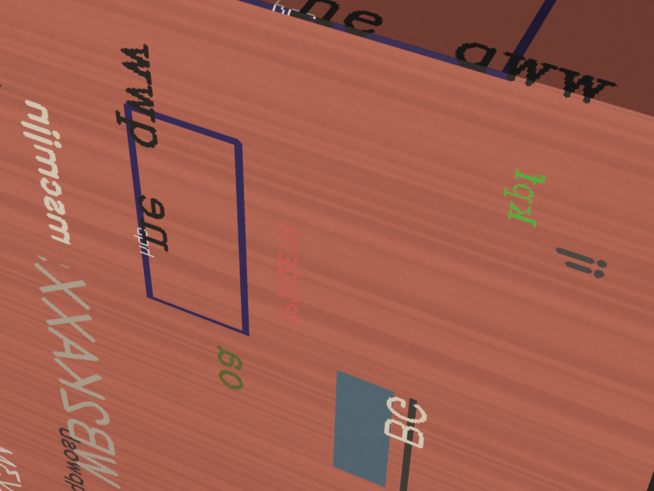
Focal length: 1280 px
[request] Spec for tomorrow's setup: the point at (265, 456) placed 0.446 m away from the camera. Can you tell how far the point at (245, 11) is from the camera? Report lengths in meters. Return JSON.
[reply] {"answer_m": 0.24}
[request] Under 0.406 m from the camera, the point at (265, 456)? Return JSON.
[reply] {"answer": true}
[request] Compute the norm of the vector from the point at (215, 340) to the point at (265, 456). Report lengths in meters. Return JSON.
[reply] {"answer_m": 0.043}
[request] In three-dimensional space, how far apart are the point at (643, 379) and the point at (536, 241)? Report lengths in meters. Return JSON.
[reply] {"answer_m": 0.038}
